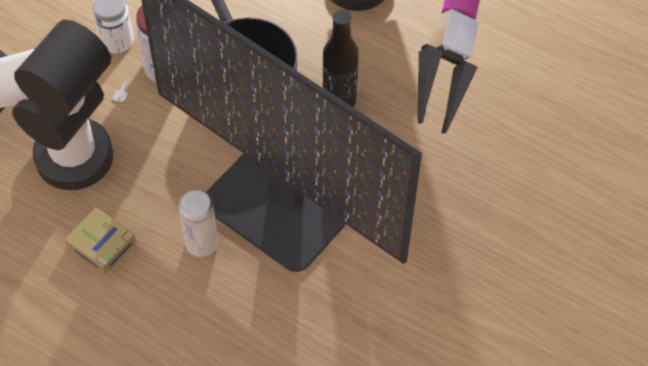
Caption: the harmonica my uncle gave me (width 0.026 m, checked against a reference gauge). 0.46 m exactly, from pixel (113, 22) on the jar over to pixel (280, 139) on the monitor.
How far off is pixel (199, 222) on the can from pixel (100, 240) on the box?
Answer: 0.19 m.
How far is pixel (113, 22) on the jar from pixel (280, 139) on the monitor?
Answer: 0.46 m.
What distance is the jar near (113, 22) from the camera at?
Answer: 2.18 m.
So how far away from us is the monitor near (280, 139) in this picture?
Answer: 1.9 m.
